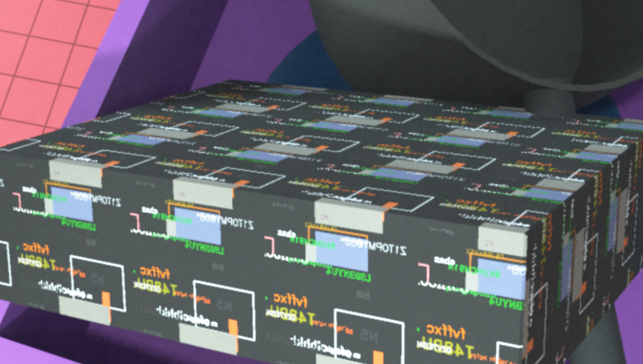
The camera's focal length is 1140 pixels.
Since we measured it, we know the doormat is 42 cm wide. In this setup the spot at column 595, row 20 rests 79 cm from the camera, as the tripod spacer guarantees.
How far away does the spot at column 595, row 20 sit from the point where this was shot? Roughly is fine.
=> That's 79 cm.
